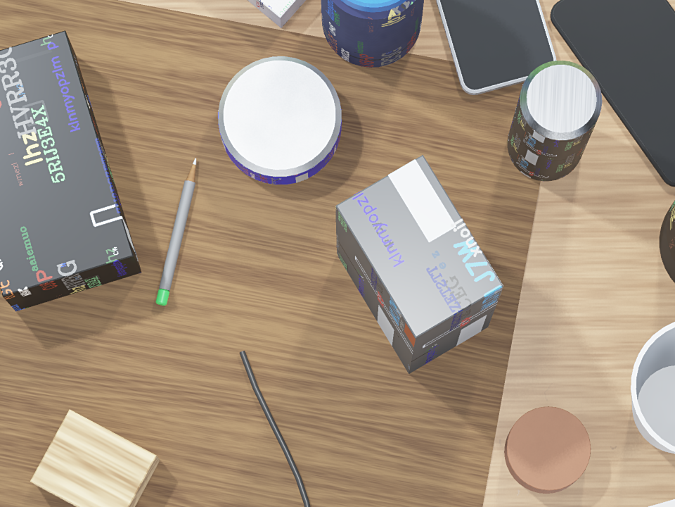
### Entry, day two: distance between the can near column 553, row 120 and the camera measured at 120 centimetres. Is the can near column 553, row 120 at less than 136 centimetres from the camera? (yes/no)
yes

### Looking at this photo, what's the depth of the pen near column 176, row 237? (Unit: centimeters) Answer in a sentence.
It's 129 centimetres away.

